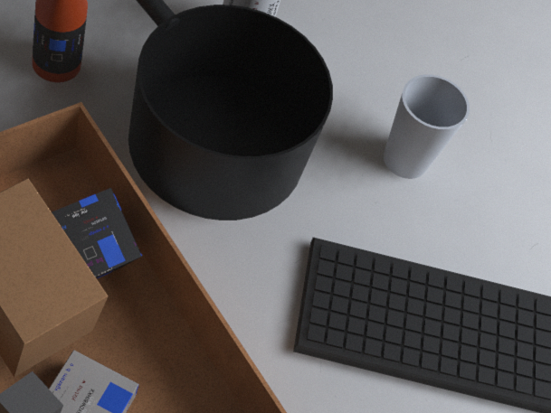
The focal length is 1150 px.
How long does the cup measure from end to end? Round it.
approx. 12 cm
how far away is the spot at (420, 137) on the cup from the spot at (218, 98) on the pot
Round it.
approx. 23 cm
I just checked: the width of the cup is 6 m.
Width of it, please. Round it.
Roughly 6 cm. The 6 m figure must have the wrong number or unit.
